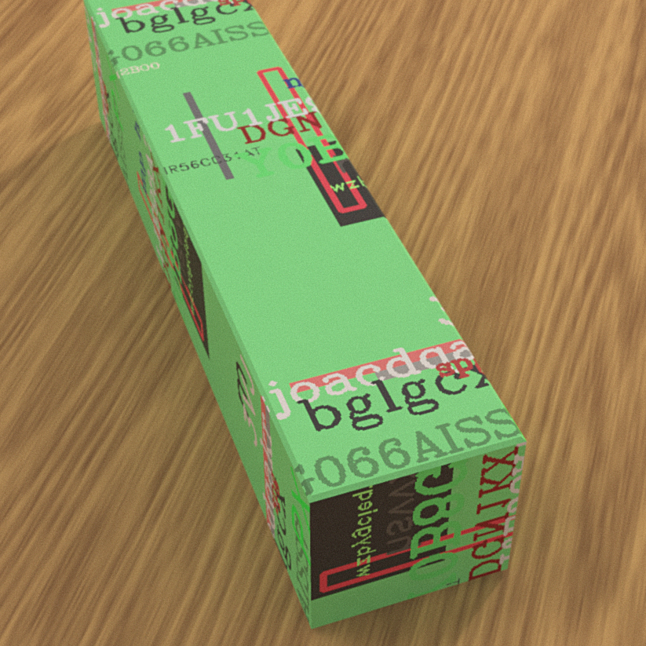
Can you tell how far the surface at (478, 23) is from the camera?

41.7 centimetres, roughly.

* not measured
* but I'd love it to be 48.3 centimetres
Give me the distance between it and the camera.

Depth: 41.7 centimetres.

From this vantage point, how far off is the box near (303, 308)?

26.5 centimetres.

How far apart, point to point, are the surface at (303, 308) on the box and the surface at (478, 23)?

I'd say 18.4 centimetres.

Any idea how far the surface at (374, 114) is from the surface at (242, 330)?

About 13.9 centimetres.

